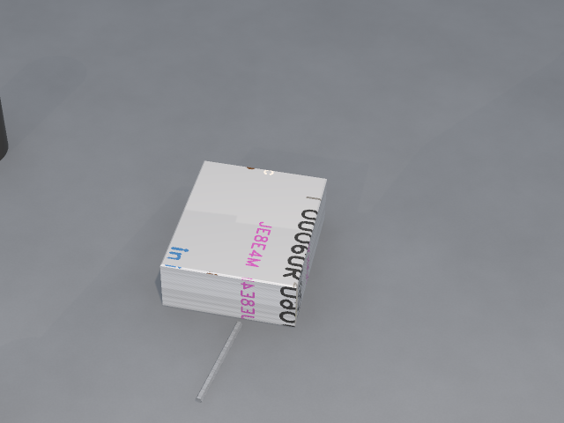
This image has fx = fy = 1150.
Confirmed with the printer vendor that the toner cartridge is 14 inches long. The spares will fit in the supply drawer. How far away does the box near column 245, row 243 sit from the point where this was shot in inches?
23.1 inches or so.
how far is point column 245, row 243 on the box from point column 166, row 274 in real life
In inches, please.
I get 1.7 inches.
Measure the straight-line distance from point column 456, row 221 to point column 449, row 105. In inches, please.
Roughly 4.4 inches.
